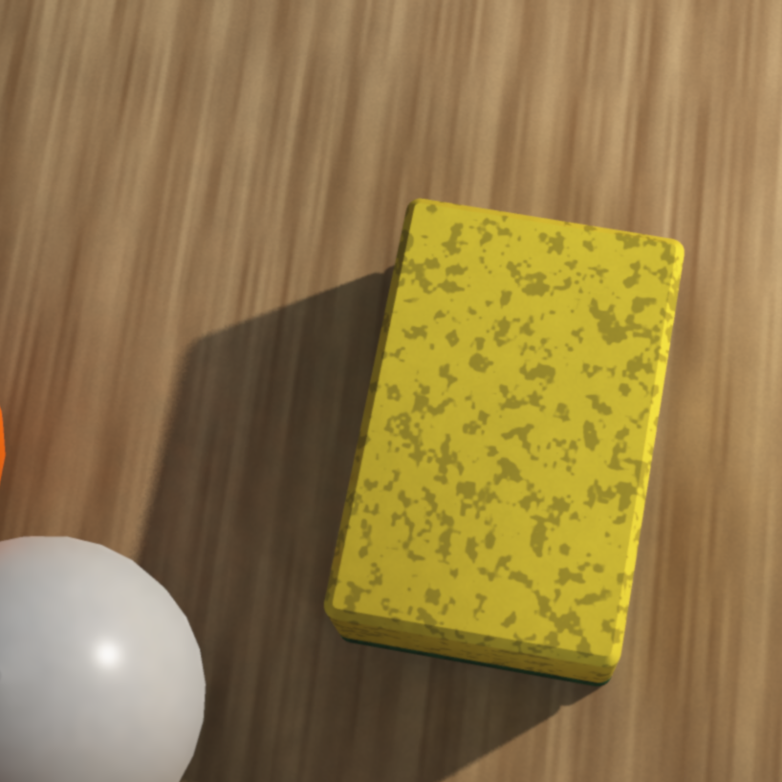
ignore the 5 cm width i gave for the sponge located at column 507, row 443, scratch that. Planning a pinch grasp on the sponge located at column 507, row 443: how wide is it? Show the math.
Distance from the camera ≈ 35.5 cm
Edges: (363, 417), (650, 465)
Apparent size = √((650 − 363)² + (465 − 417)²) = 291 px
Focal length ≈ 1660 px
Real size = distance from the camera × apparent size / focal length = 35.5 × 291 / 1660 = 6.2 cm
